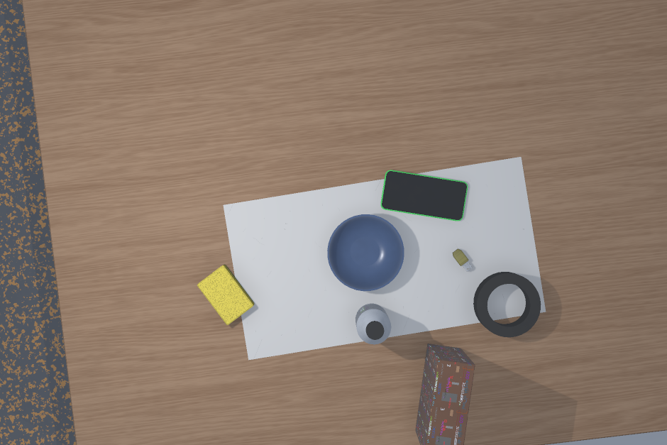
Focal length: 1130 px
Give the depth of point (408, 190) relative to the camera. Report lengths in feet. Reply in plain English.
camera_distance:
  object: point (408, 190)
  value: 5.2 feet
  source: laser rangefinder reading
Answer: The distance from the camera to point (408, 190) is 5.2 feet.
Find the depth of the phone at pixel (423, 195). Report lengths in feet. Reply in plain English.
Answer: Measured from the camera, the phone at pixel (423, 195) is 5.2 feet away.
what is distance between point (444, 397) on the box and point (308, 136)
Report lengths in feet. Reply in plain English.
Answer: The straight-line distance between point (444, 397) on the box and point (308, 136) is 1.4 feet.
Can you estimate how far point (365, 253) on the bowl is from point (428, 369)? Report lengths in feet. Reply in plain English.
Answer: From point (365, 253) on the bowl to point (428, 369) it is 0.6 feet.
